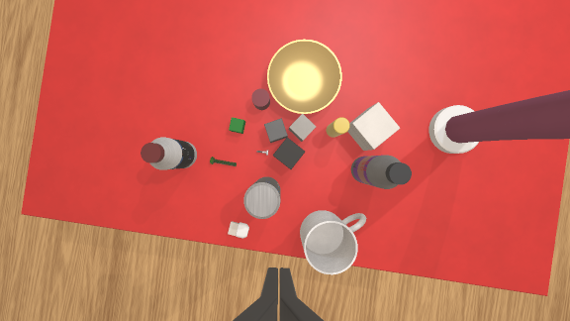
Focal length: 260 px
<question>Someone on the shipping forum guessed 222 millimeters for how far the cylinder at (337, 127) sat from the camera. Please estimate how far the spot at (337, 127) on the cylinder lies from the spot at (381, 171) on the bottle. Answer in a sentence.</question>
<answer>I'd say 104 millimeters.</answer>
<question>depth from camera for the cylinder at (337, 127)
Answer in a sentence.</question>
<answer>It's roughly 436 millimeters from the lens.</answer>
